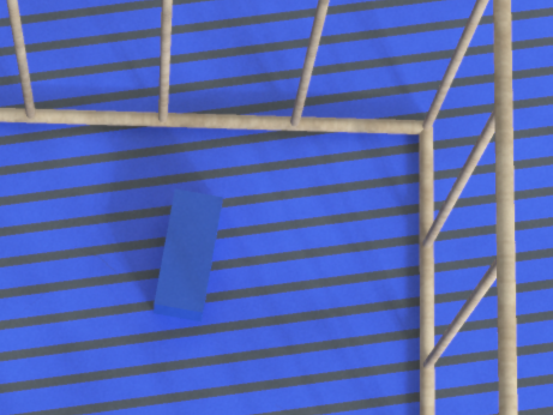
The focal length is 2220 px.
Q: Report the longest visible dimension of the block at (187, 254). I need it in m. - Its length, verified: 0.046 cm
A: Roughly 0.046 meters. The 0.046 cm figure must have the wrong number or unit.
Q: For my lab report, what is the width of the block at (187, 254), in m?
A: The block at (187, 254): about 0.018 meters.
